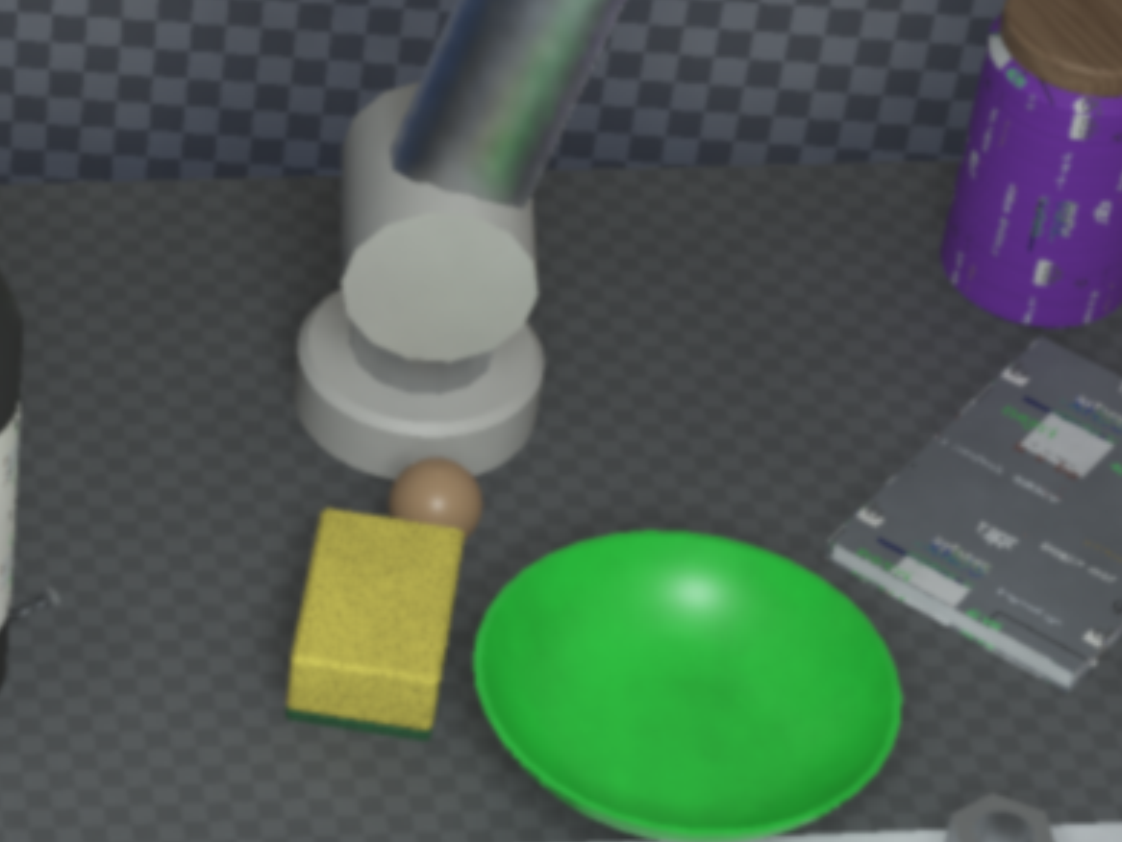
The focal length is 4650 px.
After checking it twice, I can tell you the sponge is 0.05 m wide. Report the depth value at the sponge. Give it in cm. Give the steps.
Physical span = 5.0 cm (your figure)
Edges: (302, 612), (444, 636)
Span in pixels = √((444 − 302)² + (636 − 612)²) = 144 px
Depth = focal length × physical span ÷ span in pixels = 4650 × 5.0 ÷ 144 = 161.5 cm
